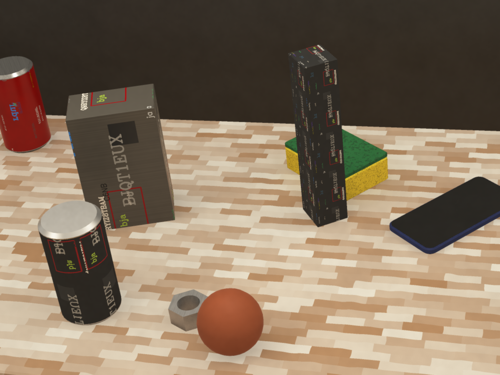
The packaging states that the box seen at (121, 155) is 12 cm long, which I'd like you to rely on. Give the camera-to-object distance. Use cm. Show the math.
Actual span = 12.0 cm (from the question)
Edge pixels: (107, 90), (132, 226)
Apparent span = sqrt((132 - 107)^2 + (226 - 90)^2) = 138 px
Focal length: about 970 px
Depth = focal length * actual span / apparent span = 970 * 12.0 / 138 = 84.3 cm
